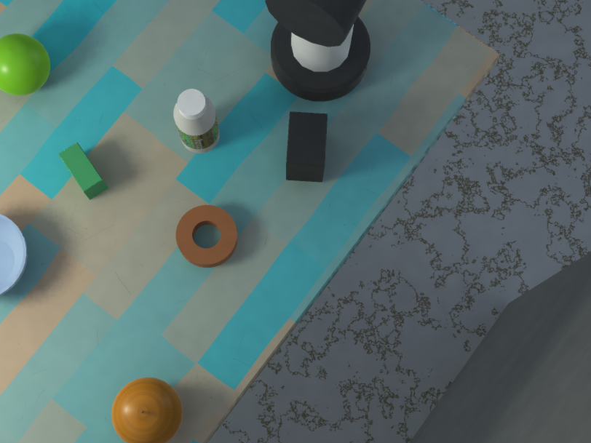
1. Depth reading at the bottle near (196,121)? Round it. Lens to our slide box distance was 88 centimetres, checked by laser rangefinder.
~99 centimetres
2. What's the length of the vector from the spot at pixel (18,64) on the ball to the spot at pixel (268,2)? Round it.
~31 centimetres
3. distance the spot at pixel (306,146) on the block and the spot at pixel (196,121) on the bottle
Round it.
~12 centimetres
